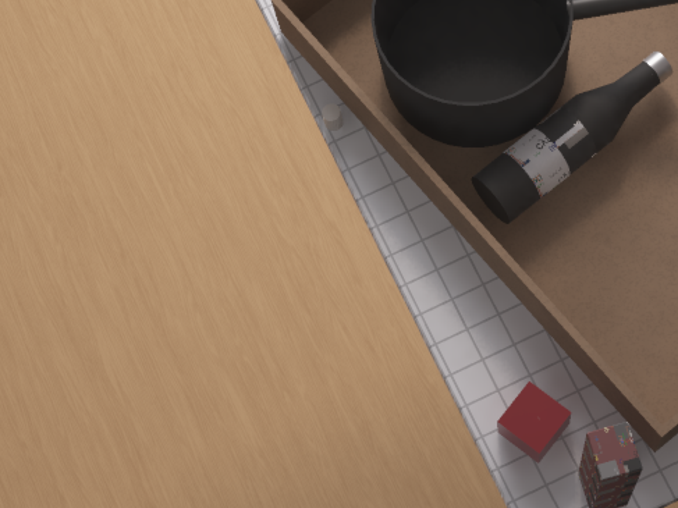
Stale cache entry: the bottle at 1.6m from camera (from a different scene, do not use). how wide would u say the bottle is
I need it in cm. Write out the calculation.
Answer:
Distance from the camera ≈ 155.7 cm
Edge pixels: (558, 110), (594, 154)
Apparent size = sqrt((594 - 558)^2 + (154 - 110)^2) = 57 px
Focal length ≈ 1550 px
Actual size = distance from the camera * apparent size / focal length = 155.7 * 57 / 1550 = 5.7 cm
